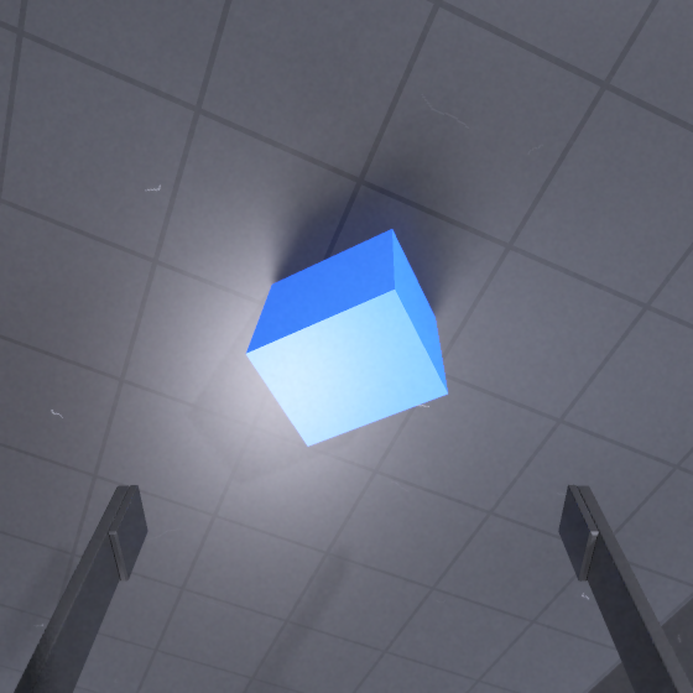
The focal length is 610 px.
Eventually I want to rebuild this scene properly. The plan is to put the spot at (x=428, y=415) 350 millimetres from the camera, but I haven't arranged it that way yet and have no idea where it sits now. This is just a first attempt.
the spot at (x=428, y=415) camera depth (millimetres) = 252
